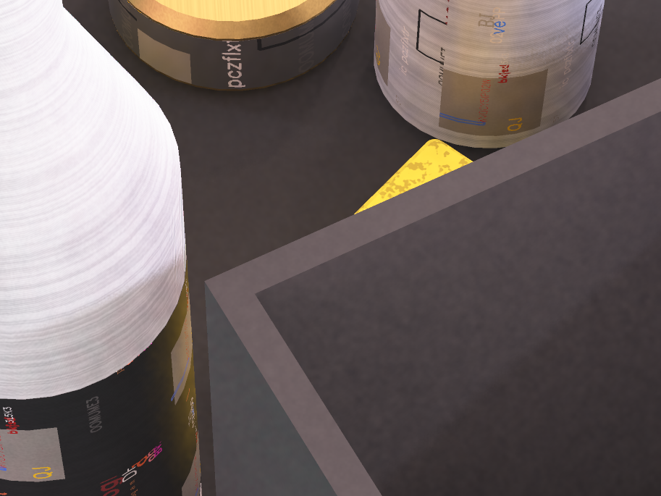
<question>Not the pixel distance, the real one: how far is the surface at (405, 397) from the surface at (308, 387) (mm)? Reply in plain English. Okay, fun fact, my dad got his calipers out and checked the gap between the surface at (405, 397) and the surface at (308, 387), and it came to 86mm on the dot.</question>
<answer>No need to estimate: it's 86mm.</answer>
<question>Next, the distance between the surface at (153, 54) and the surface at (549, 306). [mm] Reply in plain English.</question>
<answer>262mm</answer>
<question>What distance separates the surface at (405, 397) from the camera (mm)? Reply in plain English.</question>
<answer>It's 560mm away.</answer>
